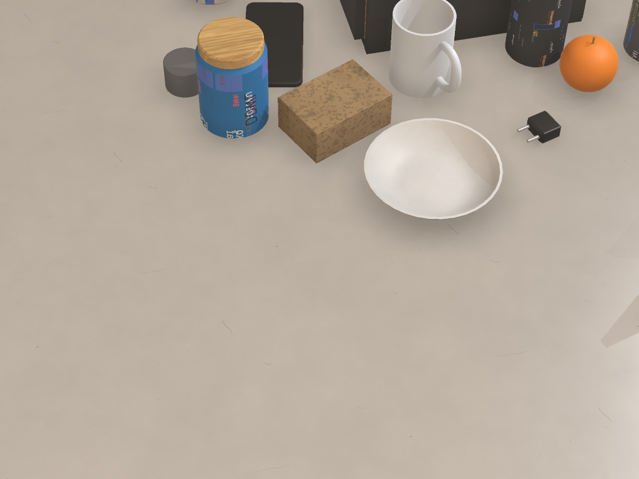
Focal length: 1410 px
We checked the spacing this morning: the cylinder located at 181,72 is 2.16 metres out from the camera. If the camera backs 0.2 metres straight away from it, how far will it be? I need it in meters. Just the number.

2.36

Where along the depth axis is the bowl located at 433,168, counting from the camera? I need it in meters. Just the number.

2.09

